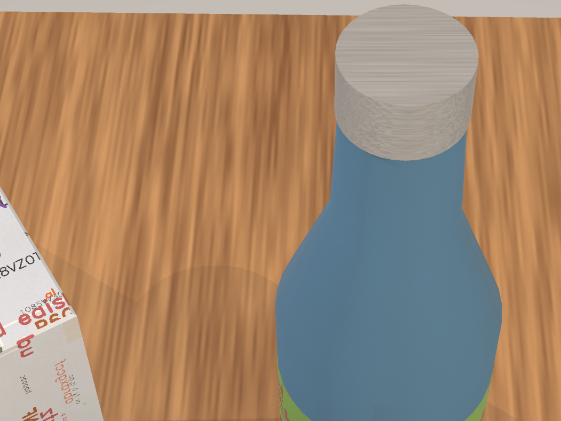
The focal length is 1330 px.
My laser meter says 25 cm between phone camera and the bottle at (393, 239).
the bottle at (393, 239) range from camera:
25 cm
